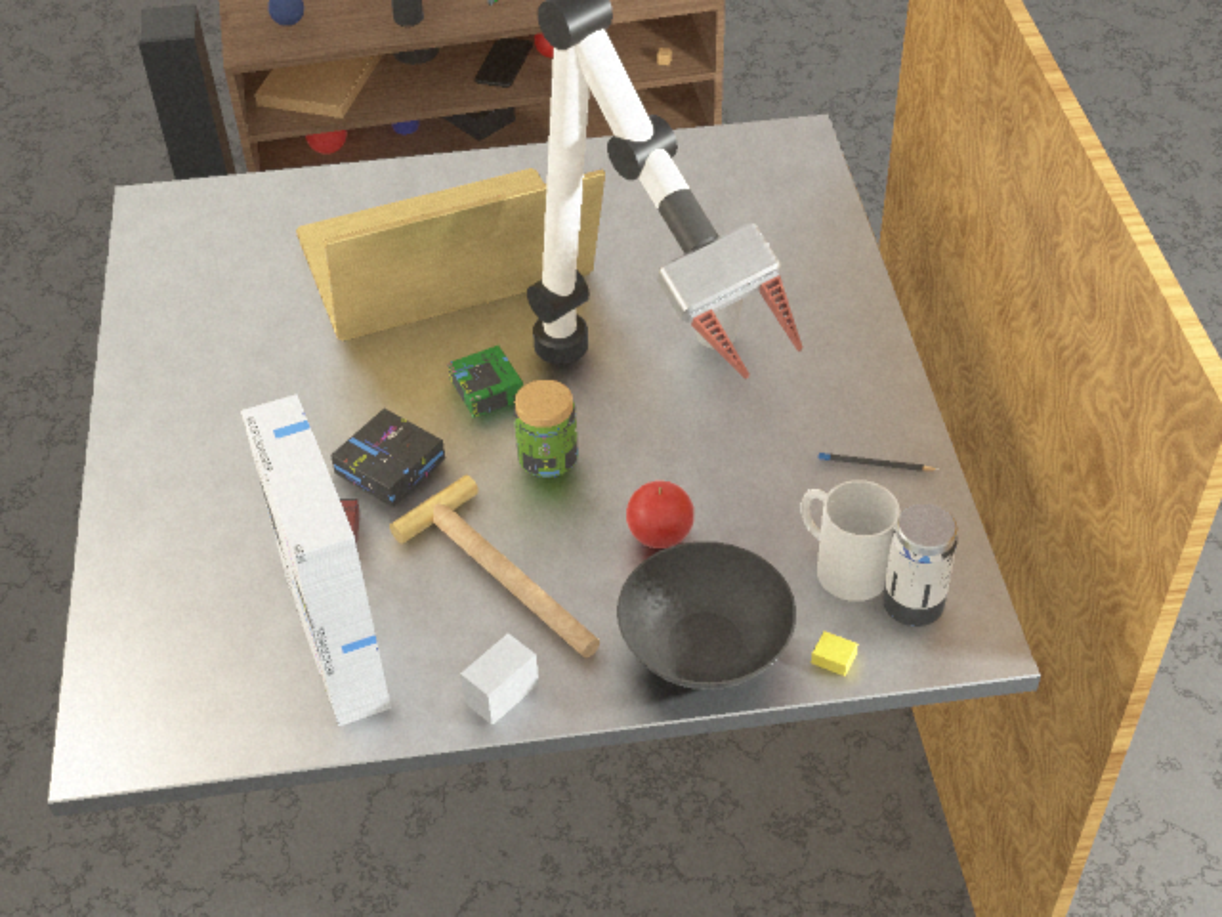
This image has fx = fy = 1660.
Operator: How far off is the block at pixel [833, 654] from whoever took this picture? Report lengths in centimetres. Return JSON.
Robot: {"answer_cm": 176}
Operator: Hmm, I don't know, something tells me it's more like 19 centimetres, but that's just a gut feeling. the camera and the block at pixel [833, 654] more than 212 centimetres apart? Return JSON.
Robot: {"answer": false}
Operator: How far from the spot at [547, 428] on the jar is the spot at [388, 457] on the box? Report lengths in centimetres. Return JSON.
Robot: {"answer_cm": 20}
